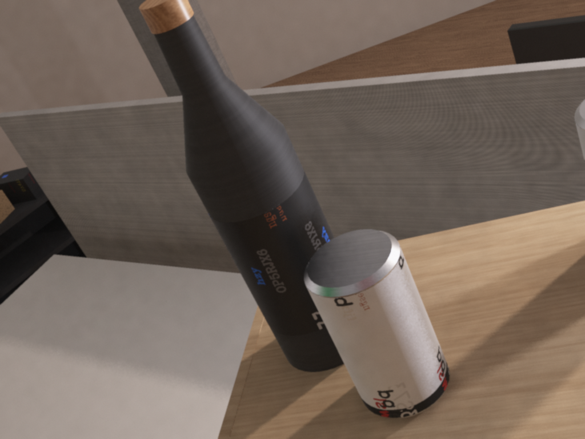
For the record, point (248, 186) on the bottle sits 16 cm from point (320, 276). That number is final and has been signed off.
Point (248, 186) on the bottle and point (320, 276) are 16 cm apart.
